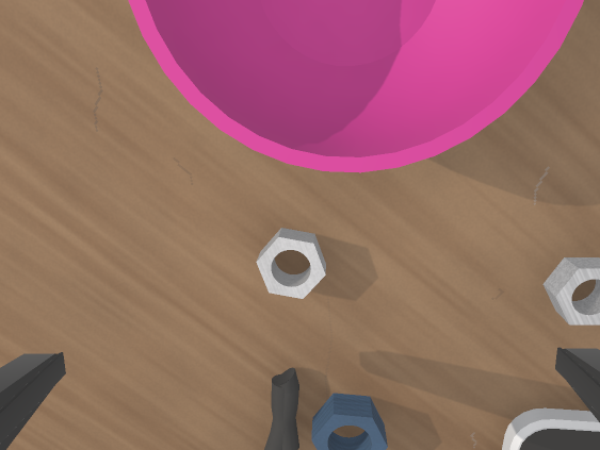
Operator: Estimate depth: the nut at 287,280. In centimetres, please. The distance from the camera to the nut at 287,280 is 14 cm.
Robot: 14
